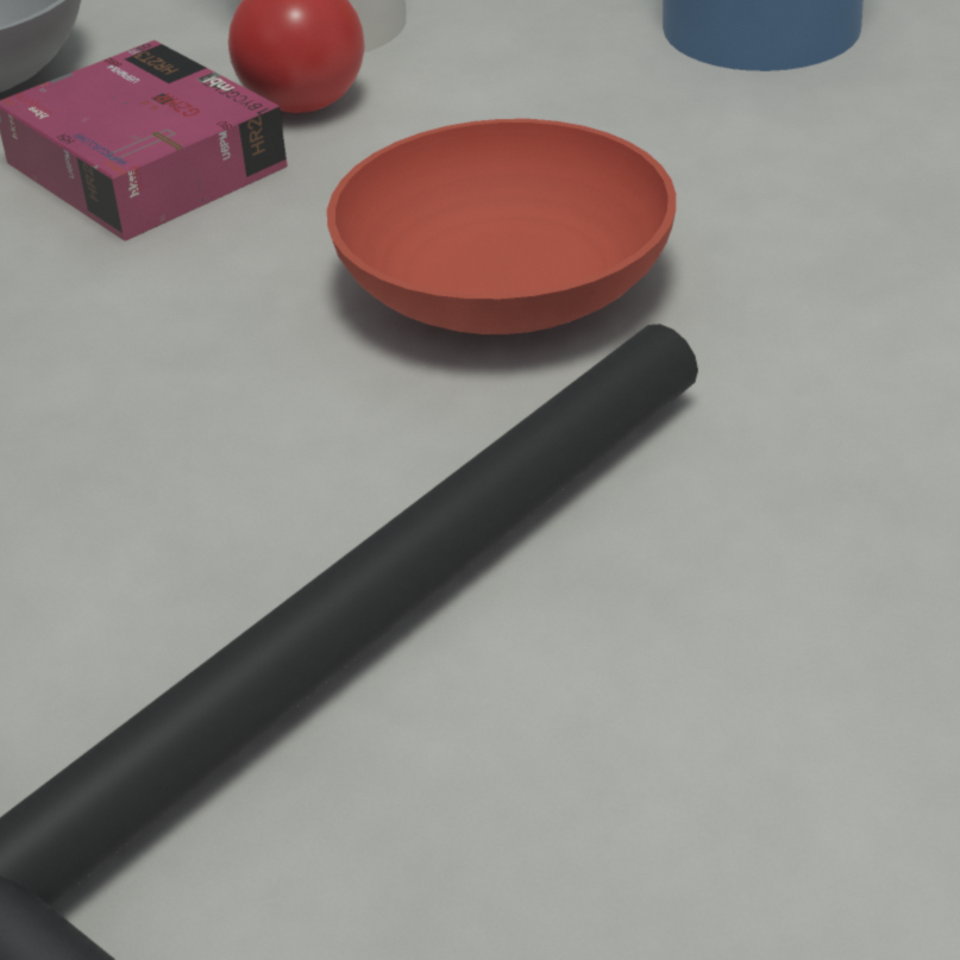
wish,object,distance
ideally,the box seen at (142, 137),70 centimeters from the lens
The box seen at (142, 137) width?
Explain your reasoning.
Distance from the camera ≈ 74.2 cm
Opposite edges: (35, 181), (256, 94)
Span in pixels = sqrt((256 - 35)^2 + (181 - 94)^2) = 238 px
Focal length ≈ 1860 px
Actual span = distance from the camera * span in pixels / focal length = 74.2 * 238 / 1860 = 9.5 cm
